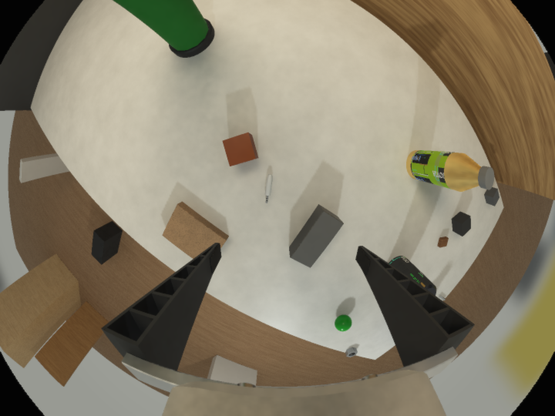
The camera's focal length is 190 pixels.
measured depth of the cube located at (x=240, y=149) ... 269 mm.
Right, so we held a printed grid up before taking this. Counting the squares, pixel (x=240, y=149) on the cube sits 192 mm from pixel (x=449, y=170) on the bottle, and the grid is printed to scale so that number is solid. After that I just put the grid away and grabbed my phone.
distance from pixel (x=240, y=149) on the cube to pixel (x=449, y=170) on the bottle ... 192 mm.
